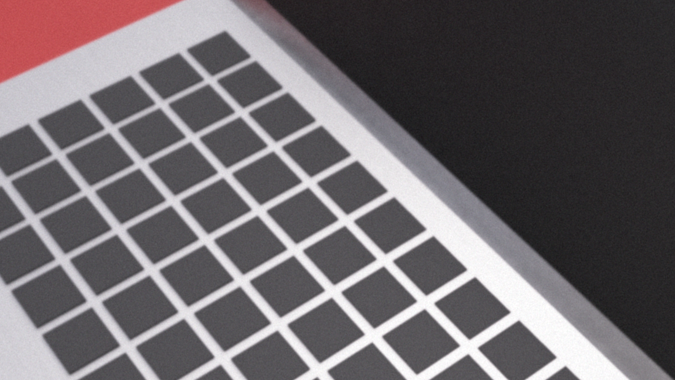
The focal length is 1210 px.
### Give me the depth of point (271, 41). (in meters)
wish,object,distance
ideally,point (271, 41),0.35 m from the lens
Approximately 0.419 m

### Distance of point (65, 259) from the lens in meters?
Approximately 0.357 m

